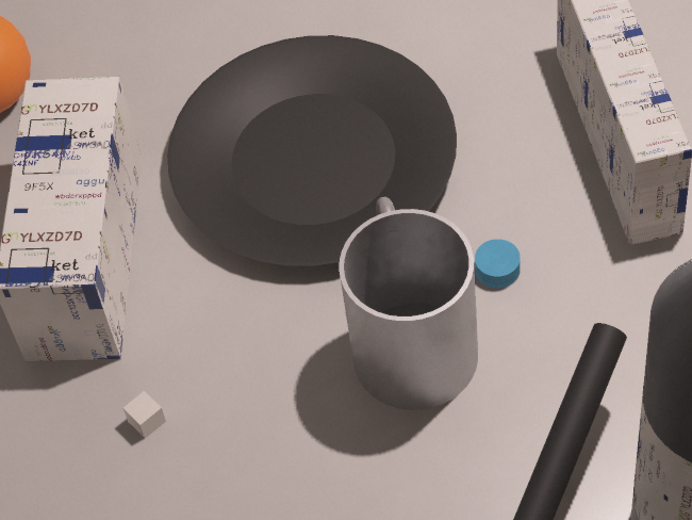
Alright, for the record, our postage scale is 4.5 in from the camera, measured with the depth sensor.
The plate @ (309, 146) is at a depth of 51.6 in.
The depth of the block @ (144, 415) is 46.5 in.
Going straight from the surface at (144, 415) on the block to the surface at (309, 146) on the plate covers 9.7 in.
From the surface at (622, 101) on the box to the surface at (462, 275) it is 6.2 in.
